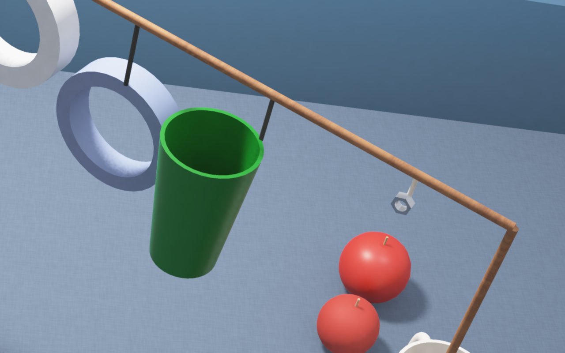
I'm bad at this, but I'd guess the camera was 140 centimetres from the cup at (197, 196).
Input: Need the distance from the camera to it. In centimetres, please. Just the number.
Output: 85.4
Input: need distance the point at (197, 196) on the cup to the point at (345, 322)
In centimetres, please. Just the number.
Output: 38.6
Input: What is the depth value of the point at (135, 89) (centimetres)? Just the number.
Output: 91.6
